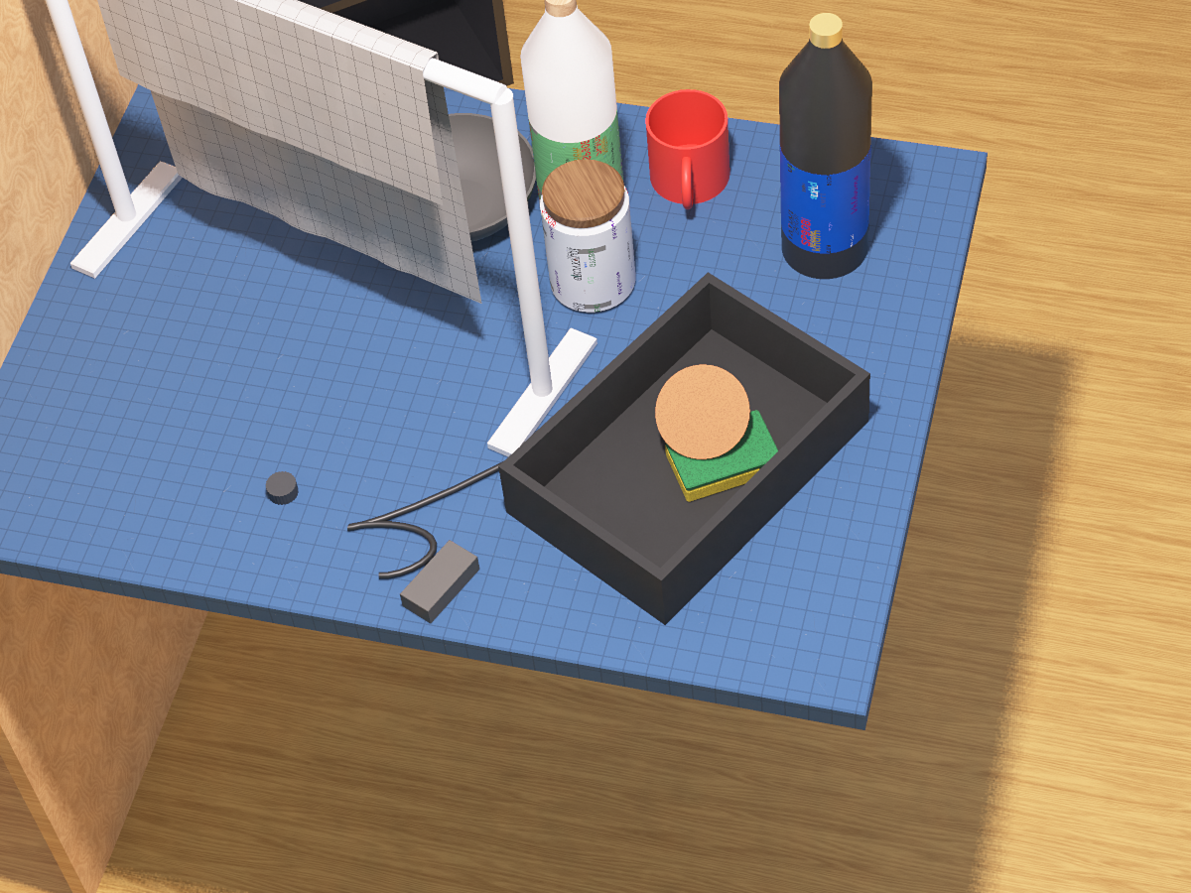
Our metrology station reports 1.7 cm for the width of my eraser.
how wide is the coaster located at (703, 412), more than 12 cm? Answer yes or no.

No.

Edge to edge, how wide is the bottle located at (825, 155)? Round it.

Around 9 cm, I'd say.

